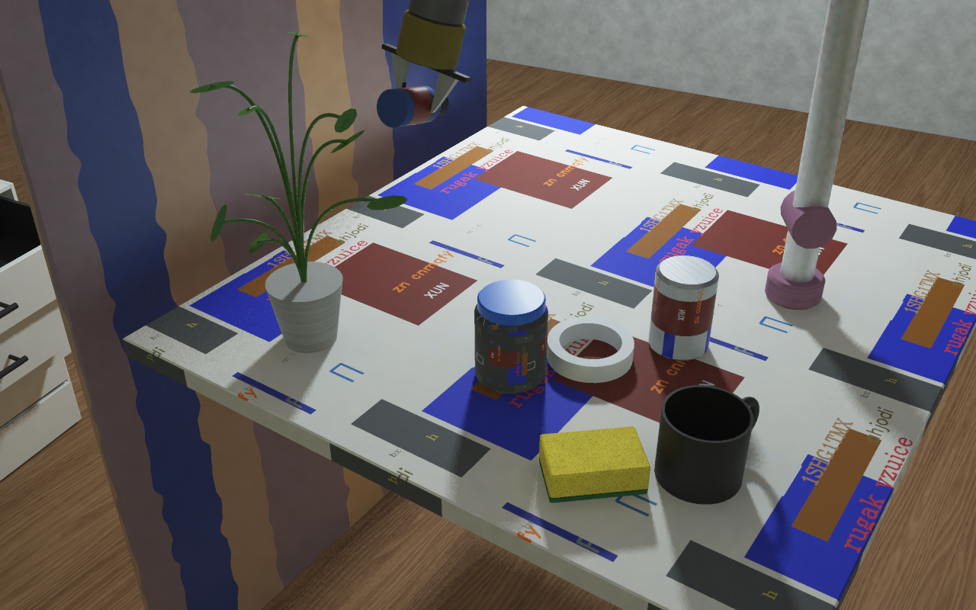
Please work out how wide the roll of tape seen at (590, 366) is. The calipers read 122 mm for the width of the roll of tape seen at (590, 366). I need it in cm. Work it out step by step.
True size = 12.2 cm (as stated)
Answer: 12.2 cm
